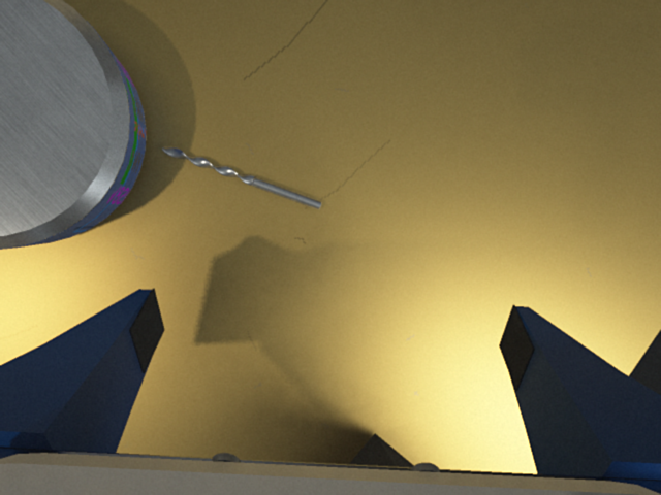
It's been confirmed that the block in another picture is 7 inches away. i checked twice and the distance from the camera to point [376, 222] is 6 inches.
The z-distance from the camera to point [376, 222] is 6 inches.
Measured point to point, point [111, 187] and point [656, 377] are 51 inches apart.
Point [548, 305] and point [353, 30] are 5 inches apart.
